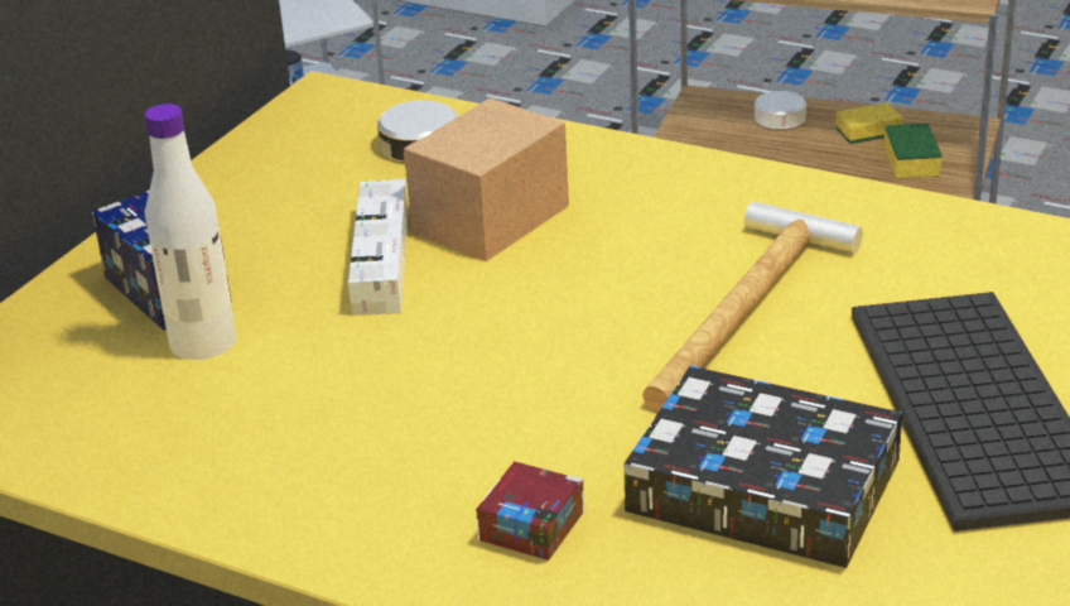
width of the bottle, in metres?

0.06 metres

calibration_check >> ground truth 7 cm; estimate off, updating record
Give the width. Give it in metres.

0.07 metres

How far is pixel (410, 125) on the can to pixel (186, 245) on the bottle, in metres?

0.49 metres

